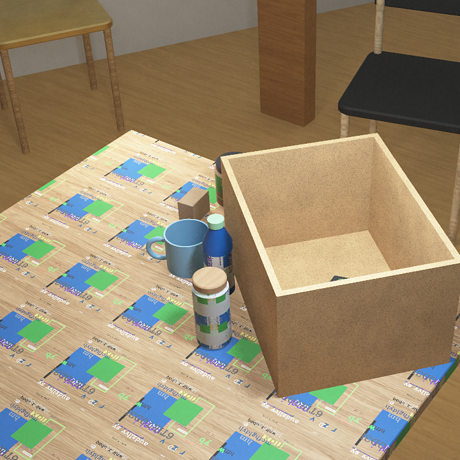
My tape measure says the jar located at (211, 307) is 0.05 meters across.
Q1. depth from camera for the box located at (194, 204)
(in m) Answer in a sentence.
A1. The box located at (194, 204) is at a depth of 1.52 meters.

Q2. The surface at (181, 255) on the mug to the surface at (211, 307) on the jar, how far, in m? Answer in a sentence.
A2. Taking depth into account, the surface at (181, 255) on the mug and the surface at (211, 307) on the jar are 0.18 meters apart.

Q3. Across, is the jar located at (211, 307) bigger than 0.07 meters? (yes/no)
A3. no

